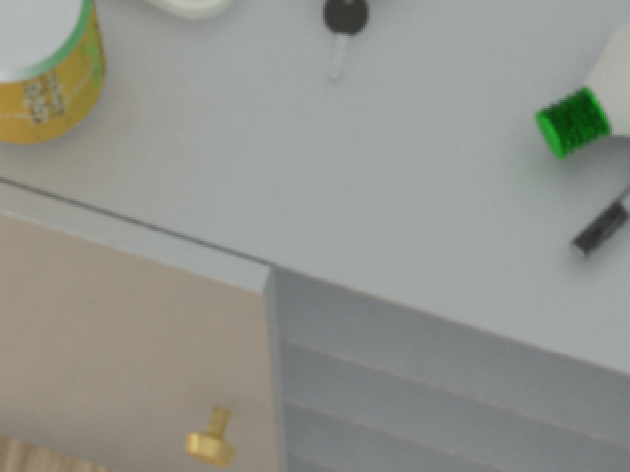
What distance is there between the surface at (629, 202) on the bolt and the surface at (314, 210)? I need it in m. 0.14 meters
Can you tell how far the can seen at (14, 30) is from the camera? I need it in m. 1.62 meters
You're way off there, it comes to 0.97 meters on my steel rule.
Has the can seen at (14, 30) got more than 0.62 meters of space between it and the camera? Yes
